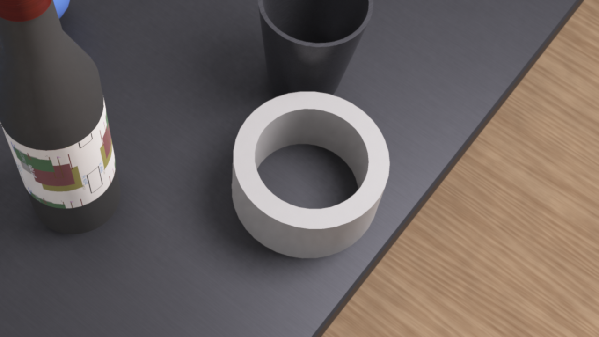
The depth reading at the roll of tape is 654 mm.
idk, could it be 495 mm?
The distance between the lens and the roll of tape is 654 mm.
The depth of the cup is 692 mm.
